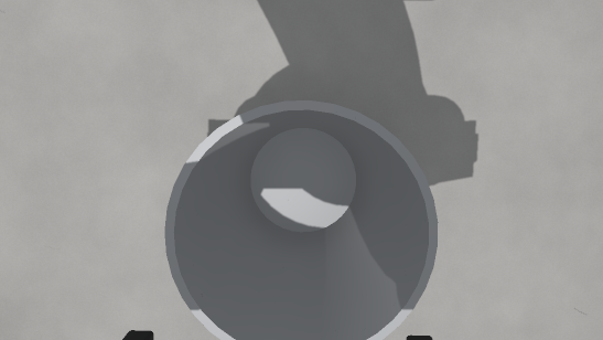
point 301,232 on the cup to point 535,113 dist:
14 centimetres
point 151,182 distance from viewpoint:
27.3 centimetres
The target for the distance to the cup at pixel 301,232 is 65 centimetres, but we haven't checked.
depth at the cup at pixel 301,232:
27.2 centimetres
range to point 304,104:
15.7 centimetres
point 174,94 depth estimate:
26.6 centimetres
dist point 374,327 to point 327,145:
11.5 centimetres
